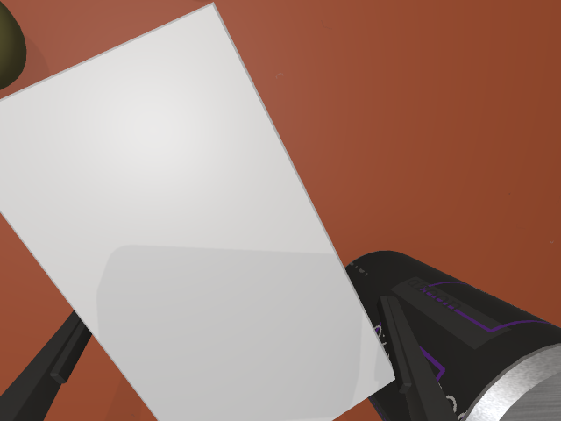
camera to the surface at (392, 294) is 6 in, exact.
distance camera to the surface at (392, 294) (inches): 6
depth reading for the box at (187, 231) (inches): 4
